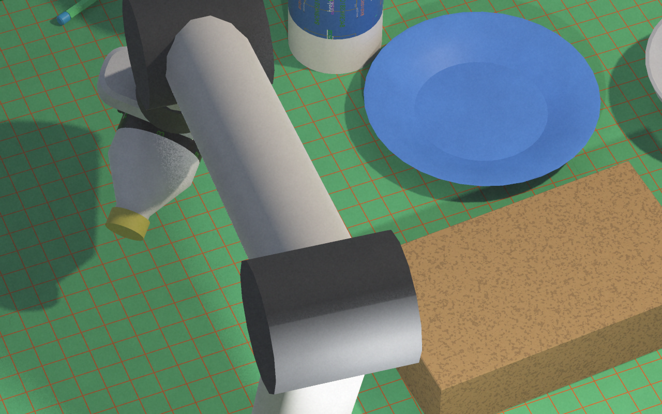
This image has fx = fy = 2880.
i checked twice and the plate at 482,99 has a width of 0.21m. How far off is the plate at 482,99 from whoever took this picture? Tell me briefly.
It's 2.59m away.
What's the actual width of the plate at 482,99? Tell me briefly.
From what you told me, 0.21m.
